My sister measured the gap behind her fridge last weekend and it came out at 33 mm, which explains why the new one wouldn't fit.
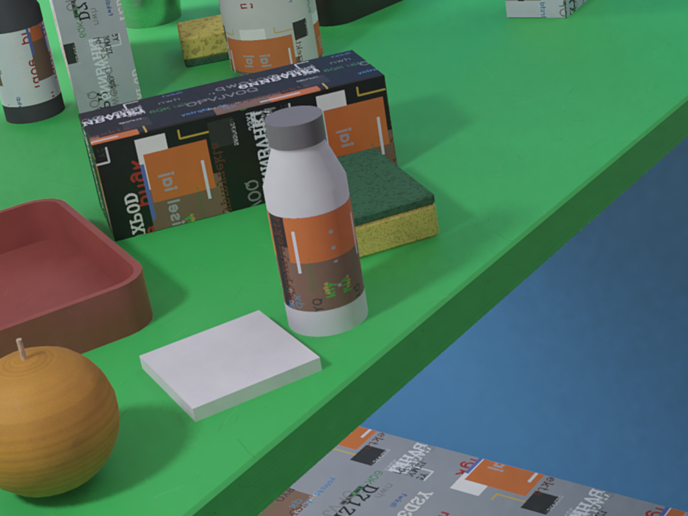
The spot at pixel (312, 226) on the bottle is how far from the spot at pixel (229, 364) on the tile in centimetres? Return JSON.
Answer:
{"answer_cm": 8.2}
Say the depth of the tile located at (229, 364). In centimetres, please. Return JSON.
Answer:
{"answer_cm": 70.9}
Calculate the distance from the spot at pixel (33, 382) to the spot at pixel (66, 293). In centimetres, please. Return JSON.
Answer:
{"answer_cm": 22.5}
